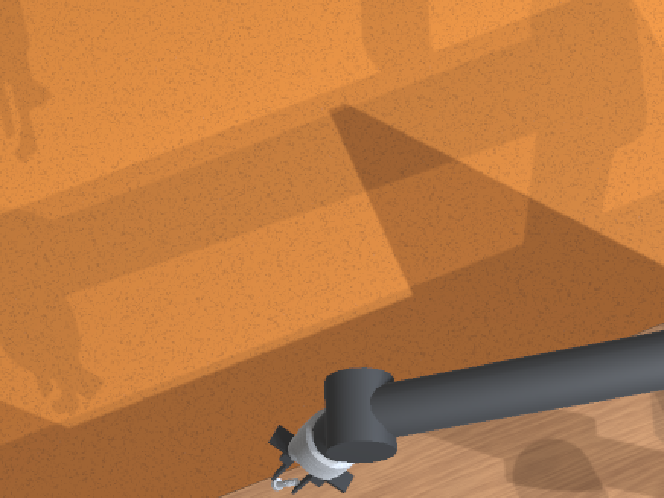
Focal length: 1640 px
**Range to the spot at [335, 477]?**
It's 1.74 m away.

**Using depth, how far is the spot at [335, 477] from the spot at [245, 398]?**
About 0.89 m apart.

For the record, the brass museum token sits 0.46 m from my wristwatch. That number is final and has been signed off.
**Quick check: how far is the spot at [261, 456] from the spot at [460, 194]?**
About 0.56 m apart.

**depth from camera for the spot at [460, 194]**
That's 2.74 m.

